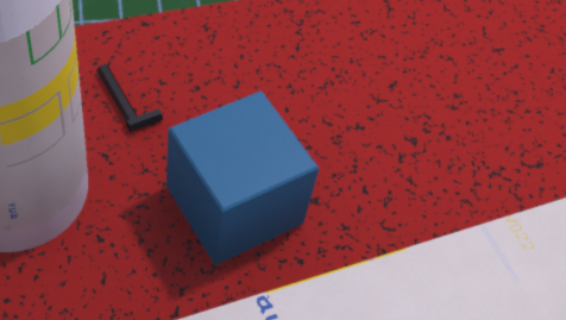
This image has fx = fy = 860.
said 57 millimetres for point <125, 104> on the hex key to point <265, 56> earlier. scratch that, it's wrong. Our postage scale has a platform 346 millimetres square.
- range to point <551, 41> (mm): 384
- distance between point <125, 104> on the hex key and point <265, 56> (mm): 65
